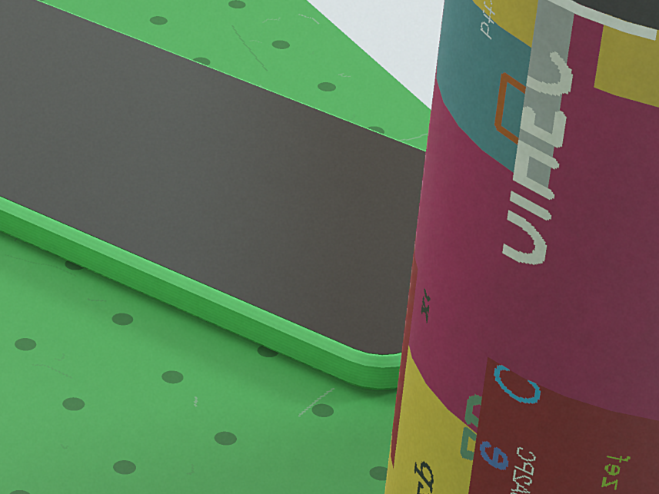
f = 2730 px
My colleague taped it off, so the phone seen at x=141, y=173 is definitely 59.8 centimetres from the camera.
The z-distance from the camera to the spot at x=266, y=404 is 54.6 centimetres.
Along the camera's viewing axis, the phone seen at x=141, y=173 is 59.8 centimetres out.
